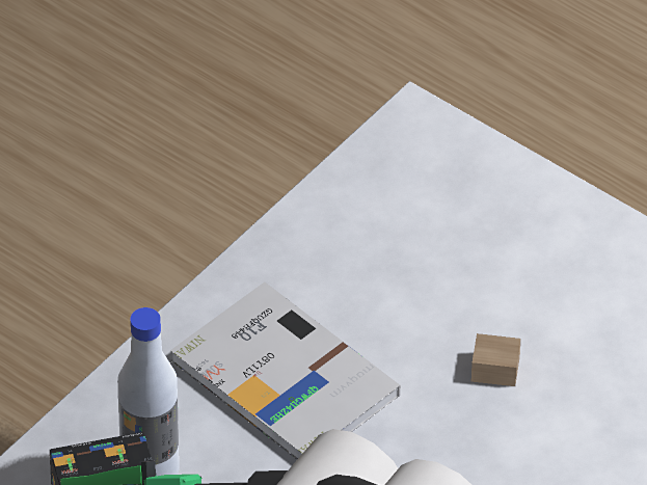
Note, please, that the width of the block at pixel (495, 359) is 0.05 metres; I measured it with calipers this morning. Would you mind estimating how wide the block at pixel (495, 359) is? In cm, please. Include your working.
True size = 5.0 cm (as stated)
So the width is 5.0 cm.
